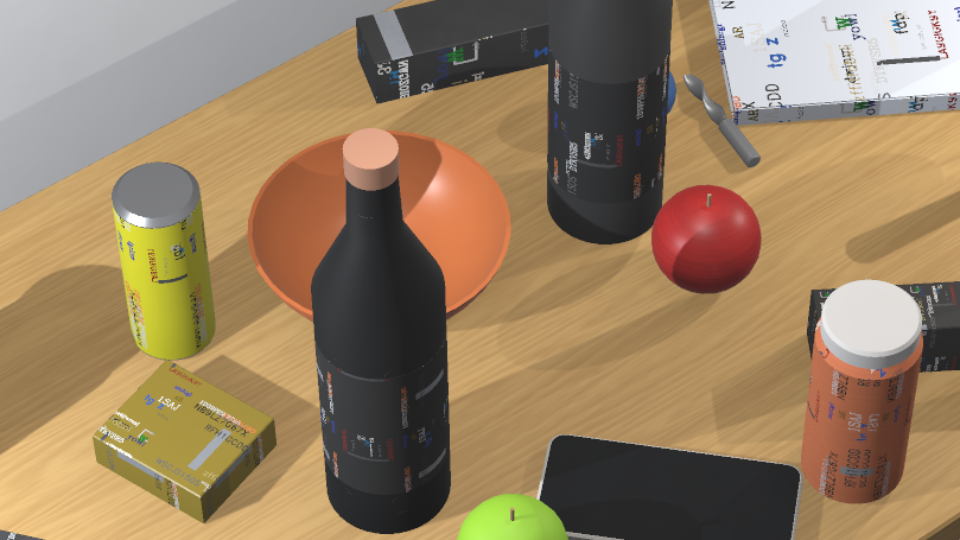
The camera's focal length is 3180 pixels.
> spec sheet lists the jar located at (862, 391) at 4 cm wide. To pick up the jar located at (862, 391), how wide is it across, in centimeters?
4 cm.
